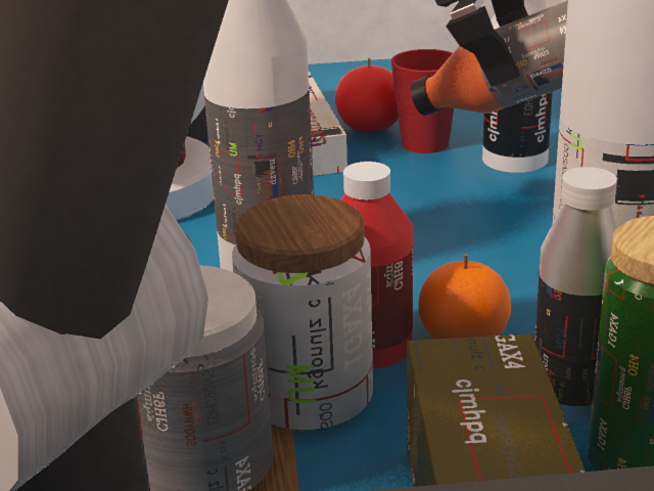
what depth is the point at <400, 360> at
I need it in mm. 748
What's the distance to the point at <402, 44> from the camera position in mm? 1299
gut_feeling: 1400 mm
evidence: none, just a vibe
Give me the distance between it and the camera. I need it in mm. 1299
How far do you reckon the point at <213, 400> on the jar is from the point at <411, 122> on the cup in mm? 516
